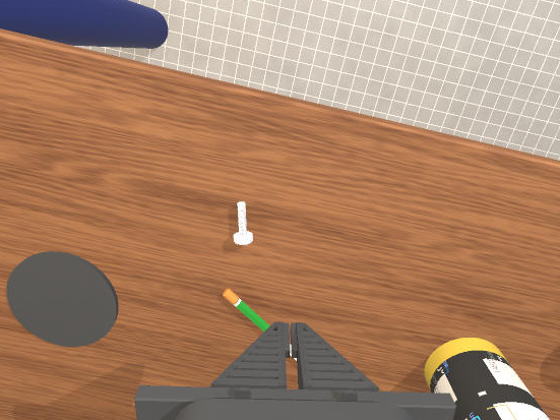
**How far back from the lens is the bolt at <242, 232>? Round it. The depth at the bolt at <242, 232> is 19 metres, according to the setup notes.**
Roughly 0.29 metres. The 19 metres figure must have the wrong number or unit.

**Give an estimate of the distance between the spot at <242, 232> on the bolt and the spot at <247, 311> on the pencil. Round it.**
~0.07 metres.

